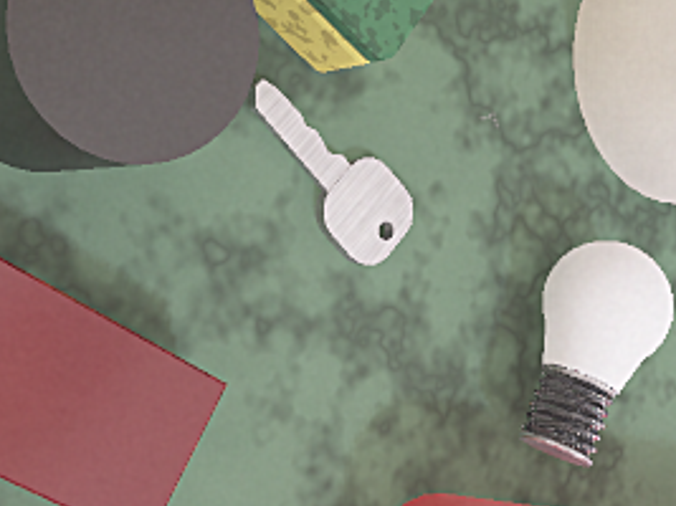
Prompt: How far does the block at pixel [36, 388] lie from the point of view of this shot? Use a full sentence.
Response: The z-distance from the camera to the block at pixel [36, 388] is 182 millimeters.

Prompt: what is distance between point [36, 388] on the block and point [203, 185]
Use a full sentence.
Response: The Euclidean distance from point [36, 388] on the block to point [203, 185] measures 55 millimeters.

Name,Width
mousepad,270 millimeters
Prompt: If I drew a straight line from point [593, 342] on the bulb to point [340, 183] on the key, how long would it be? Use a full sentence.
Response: Taking depth into account, point [593, 342] on the bulb and point [340, 183] on the key are 65 millimeters apart.

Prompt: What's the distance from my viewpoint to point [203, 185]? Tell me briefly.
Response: The depth of point [203, 185] is 218 millimeters.

